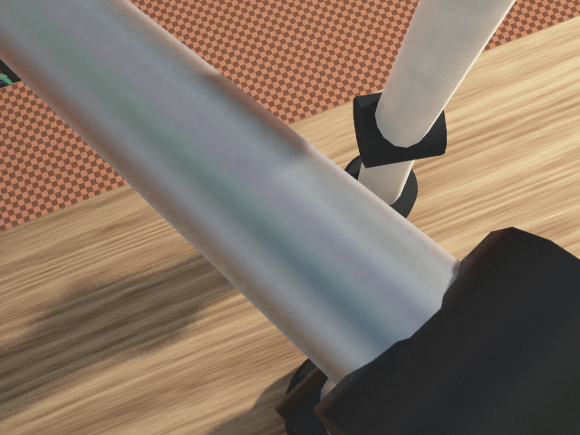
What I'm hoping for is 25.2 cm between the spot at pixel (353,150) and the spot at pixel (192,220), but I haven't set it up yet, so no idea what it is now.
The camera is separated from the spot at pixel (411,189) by 83.2 cm.
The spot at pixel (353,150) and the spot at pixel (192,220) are 50.7 cm apart.
